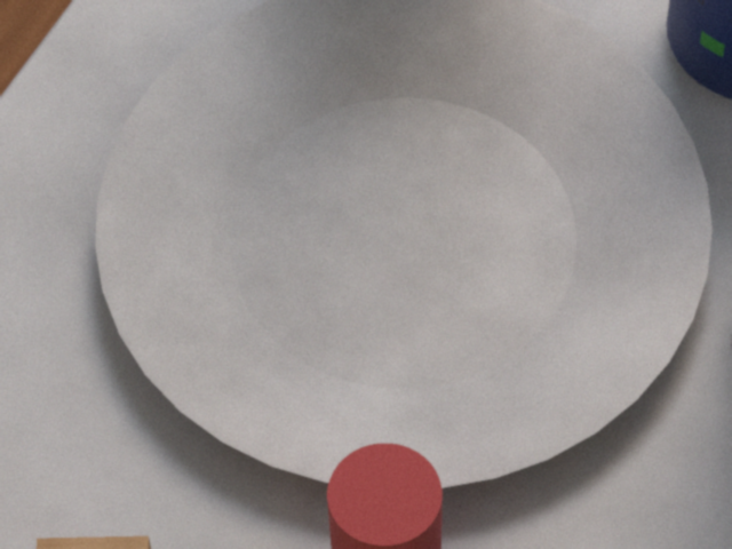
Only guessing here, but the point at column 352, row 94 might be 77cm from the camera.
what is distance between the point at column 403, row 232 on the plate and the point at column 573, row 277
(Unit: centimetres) 6
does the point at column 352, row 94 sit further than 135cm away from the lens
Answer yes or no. No.
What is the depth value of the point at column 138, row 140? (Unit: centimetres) 86
